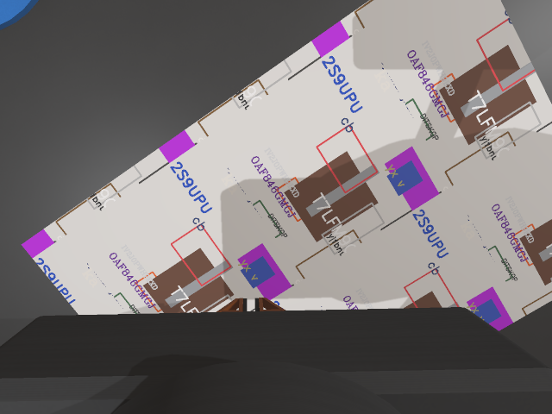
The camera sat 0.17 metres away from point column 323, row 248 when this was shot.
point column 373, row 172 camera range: 0.166 metres
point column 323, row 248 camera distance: 0.17 metres
